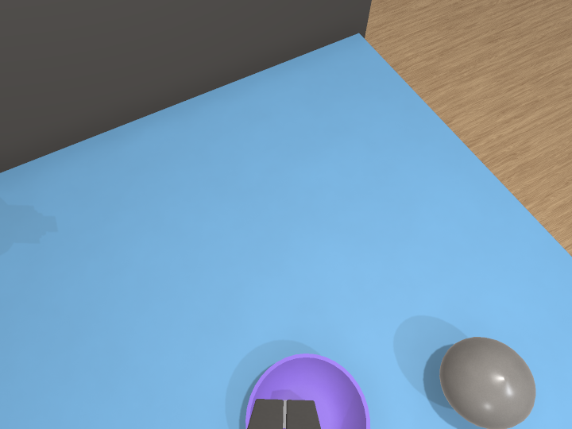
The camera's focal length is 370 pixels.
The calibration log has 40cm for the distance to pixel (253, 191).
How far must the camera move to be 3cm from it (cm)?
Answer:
That comes to 37cm.
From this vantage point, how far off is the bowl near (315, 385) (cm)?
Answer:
The camera is 30.7cm from the bowl near (315, 385).
